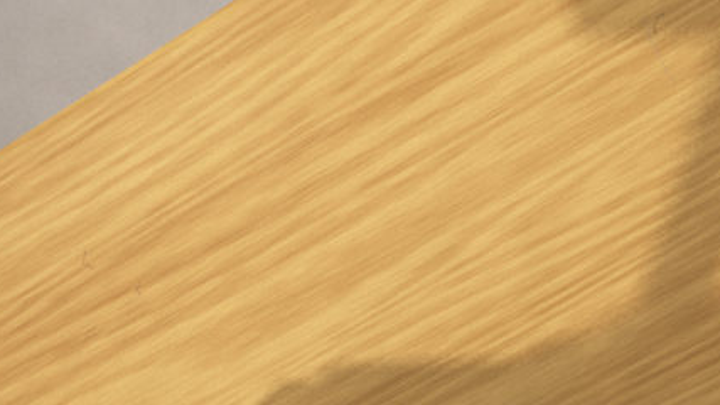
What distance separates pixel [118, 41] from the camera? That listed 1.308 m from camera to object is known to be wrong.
0.777 m.

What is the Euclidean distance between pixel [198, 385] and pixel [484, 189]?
0.085 m.

